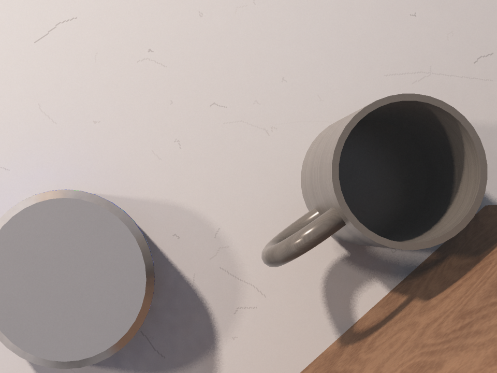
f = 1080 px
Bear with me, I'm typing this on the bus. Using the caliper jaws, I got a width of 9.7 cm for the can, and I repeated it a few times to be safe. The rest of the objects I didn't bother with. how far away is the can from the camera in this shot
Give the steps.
Actual span = 9.7 cm (as stated)
Edges: (1, 342), (128, 215)
Span in pixels = √((128 − 1)² + (342 − 215)²) = 180 px
Depth = focal length × actual span ÷ span in pixels = 1080 × 9.7 ÷ 180 = 58.2 cm
